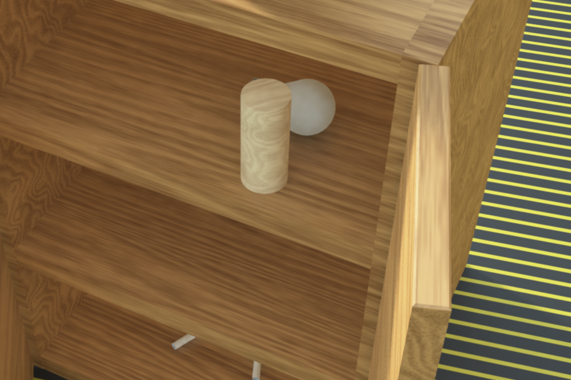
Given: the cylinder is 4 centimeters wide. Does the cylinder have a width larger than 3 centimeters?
yes
